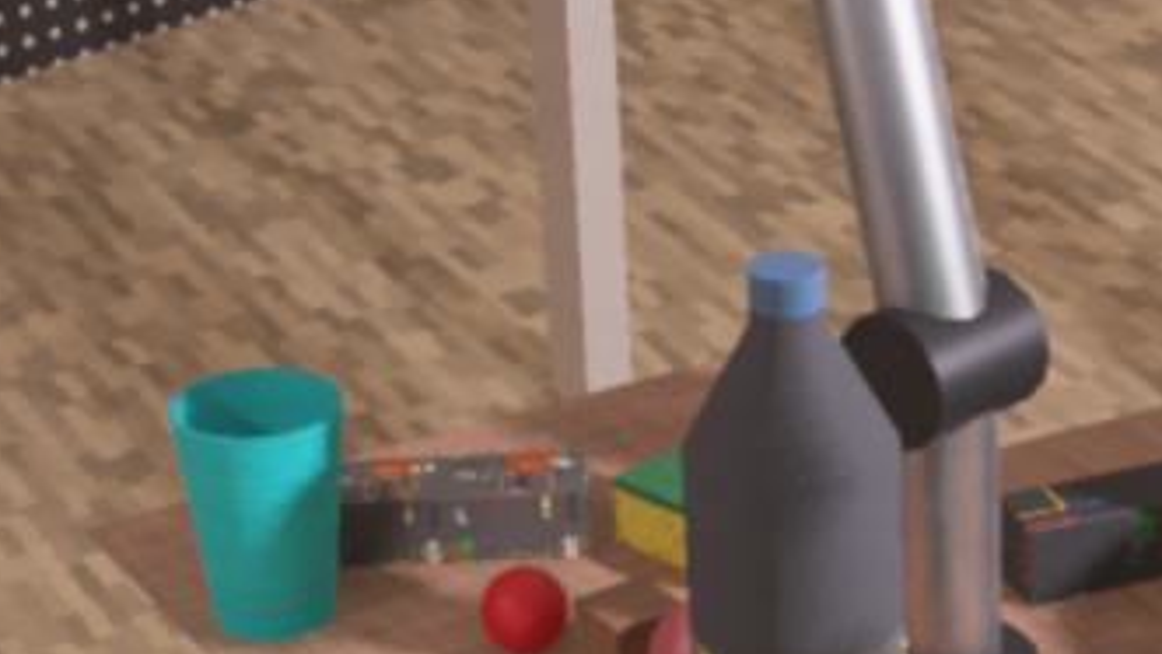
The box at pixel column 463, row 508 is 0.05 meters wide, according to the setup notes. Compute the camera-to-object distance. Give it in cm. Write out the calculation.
Real span = 5.0 cm, as given
Opposite edges: (459, 454), (464, 559)
Span in pixels = √((464 - 459)² + (559 - 454)²) = 105 px
Focal length ≈ 4250 px
Depth = focal length · real span / span in pixels = 4250 · 5.0 / 105 = 202.4 cm
